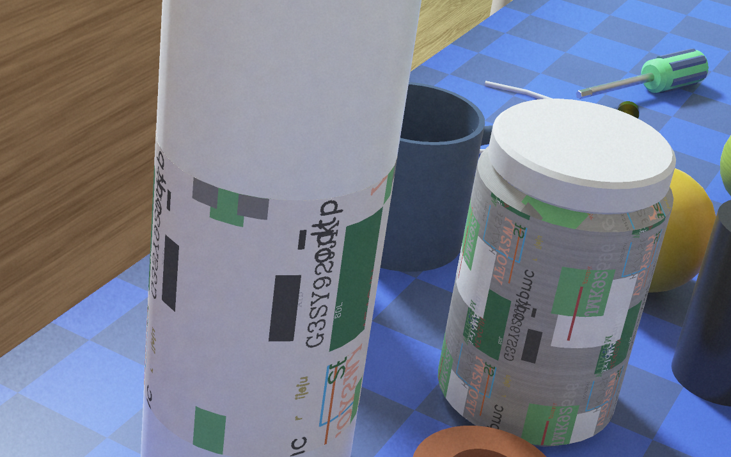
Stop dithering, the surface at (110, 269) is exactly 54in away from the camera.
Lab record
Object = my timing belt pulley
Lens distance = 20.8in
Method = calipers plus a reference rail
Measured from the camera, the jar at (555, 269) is 24.3in away.
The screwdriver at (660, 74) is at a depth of 41.7in.
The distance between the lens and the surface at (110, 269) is 54in.
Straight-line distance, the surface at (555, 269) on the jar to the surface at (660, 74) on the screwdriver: 19.2in.
